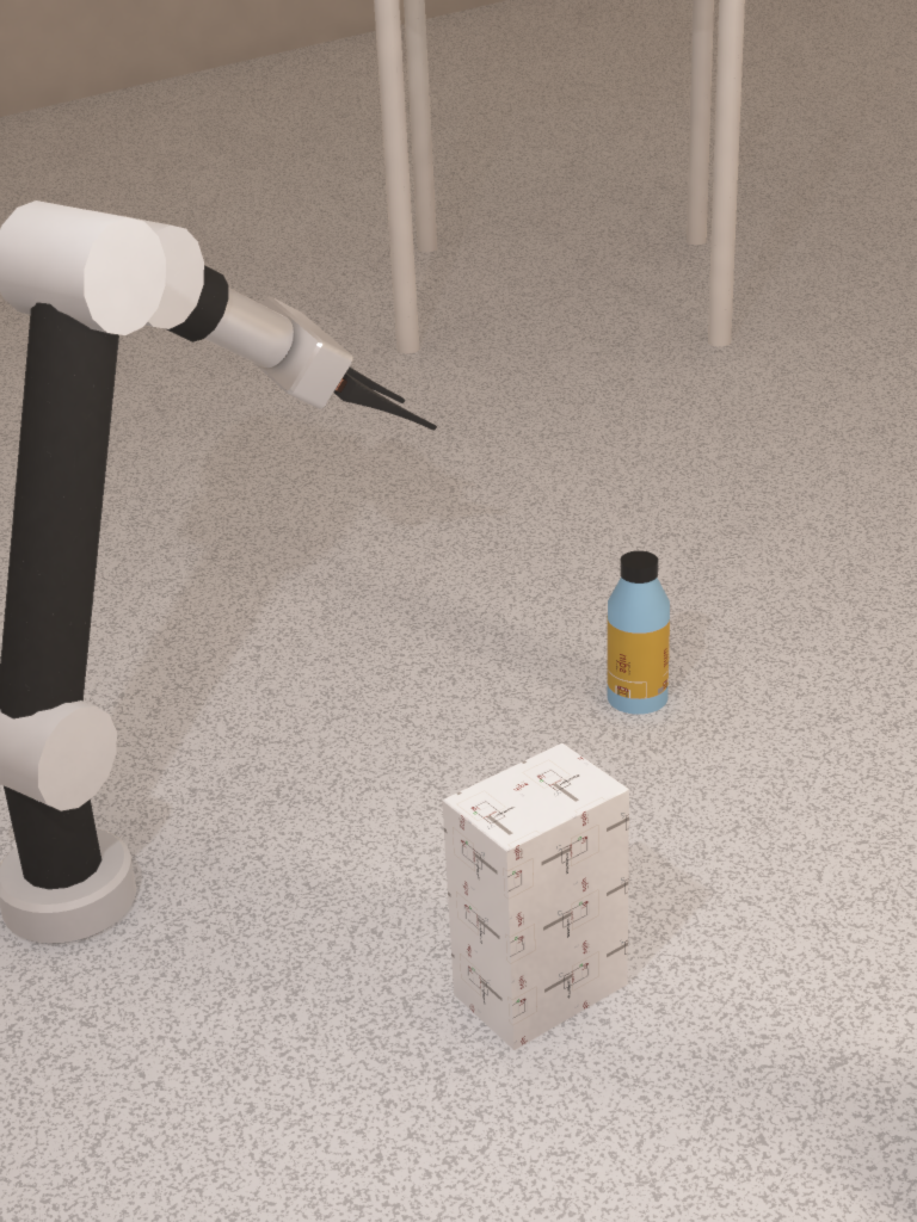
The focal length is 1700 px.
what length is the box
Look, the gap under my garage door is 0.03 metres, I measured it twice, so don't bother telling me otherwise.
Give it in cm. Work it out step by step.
Depth ≈ 106.5 cm
Endpoints: (533, 757), (549, 1029)
Apparent span = √((549 − 533)² + (1029 − 757)²) = 272 px
Real span = depth × apparent span / focal length = 106.5 × 272 / 1700 = 17.0 cm
